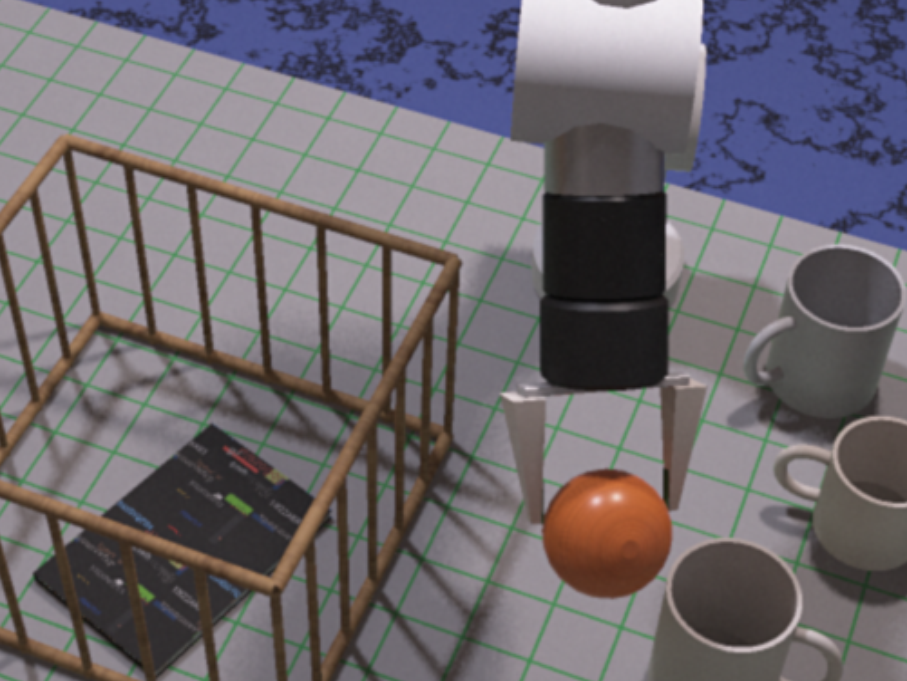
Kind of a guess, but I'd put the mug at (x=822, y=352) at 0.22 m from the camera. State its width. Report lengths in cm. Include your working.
Depth ≈ 135.0 cm
Endpoints: (780, 304), (886, 357)
Span in the image = √((886 − 780)² + (357 − 304)²) = 119 px
Focal length ≈ 1830 px
Real span = depth × span in the image ÷ focal length = 135.0 × 119 ÷ 1830 = 8.8 cm
